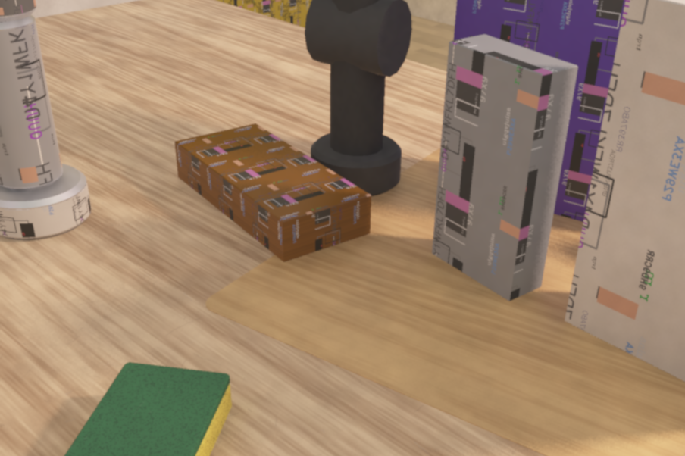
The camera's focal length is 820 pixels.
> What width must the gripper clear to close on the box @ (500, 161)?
9.4cm
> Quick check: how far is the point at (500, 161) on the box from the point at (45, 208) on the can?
36.1cm
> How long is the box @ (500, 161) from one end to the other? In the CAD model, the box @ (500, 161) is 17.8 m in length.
Roughly 17.8cm. The 17.8 m figure must have the wrong number or unit.
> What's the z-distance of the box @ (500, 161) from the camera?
57.9cm
